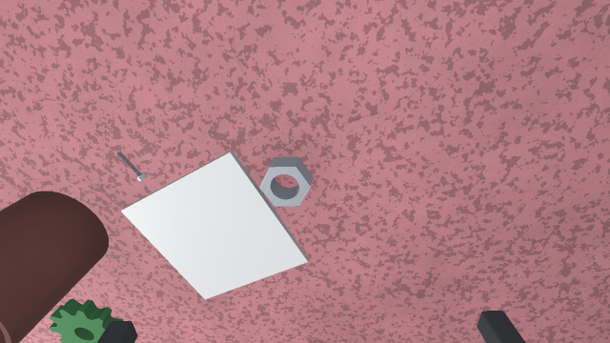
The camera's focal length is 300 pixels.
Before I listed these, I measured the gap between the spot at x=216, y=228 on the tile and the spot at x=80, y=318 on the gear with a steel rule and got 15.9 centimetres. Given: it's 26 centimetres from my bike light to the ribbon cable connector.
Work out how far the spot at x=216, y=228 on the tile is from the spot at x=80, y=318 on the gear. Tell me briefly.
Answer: Using the given value, 15.9 centimetres.
